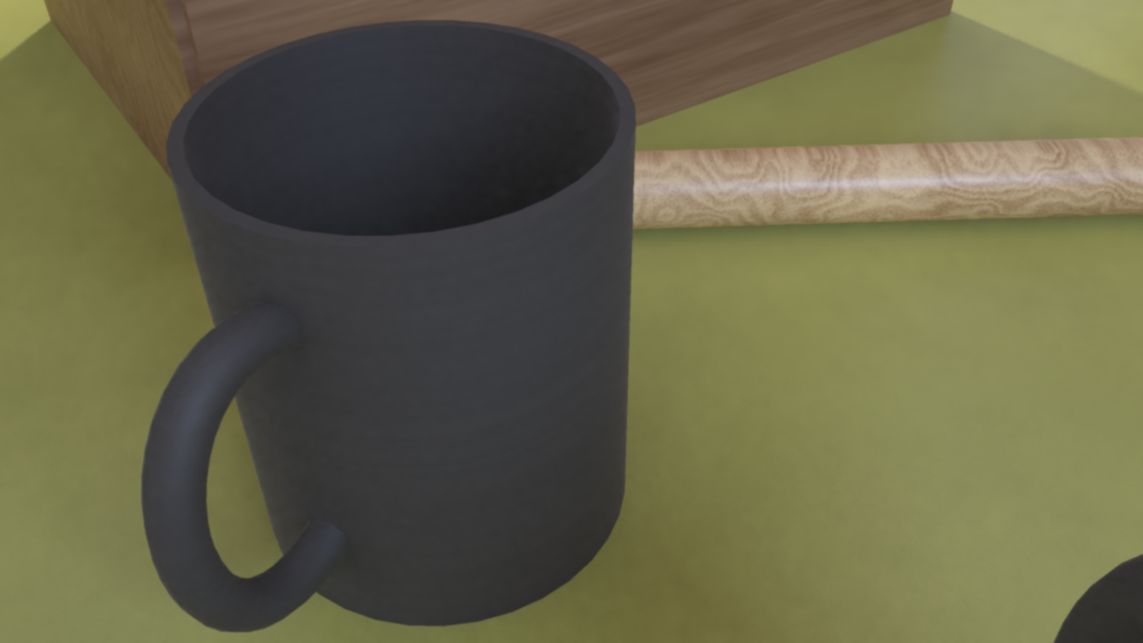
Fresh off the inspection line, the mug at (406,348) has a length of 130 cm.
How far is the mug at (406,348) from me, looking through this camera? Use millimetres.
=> The camera is 181 mm from the mug at (406,348).
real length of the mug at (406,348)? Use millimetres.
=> That 130 cm doesn't fit this picture. I'd estimate 130 mm.
